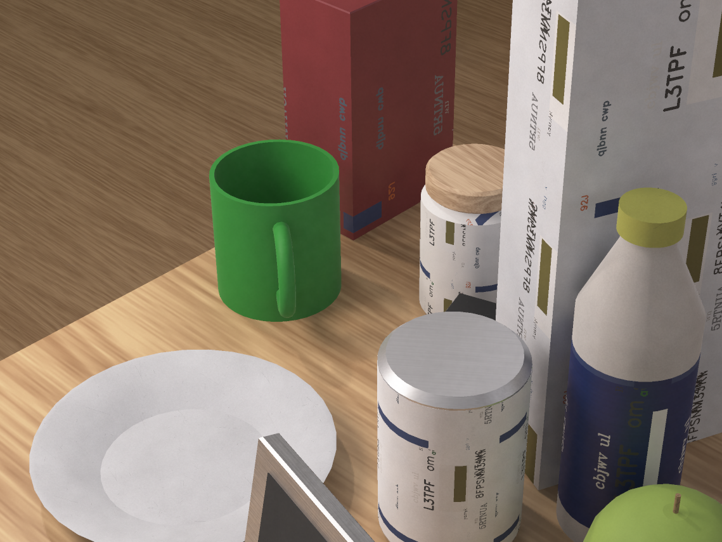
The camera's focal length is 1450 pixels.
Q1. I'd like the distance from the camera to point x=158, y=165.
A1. 2640 mm or so.

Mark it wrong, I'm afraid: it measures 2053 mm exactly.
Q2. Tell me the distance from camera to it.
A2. No need to estimate: it's 2053 mm.

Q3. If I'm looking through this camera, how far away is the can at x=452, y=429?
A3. 522 mm from the camera.

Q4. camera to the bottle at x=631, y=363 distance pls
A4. Depth: 515 mm.

